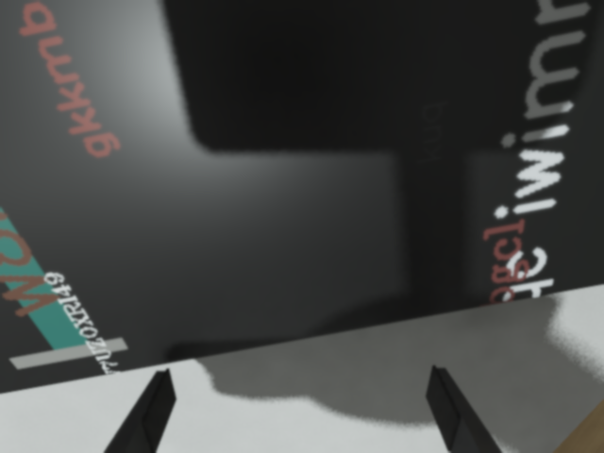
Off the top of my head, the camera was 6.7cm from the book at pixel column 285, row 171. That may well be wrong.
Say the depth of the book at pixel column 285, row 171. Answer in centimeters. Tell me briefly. Approximately 6.4cm.
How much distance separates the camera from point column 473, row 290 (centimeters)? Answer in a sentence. It's 8cm away.
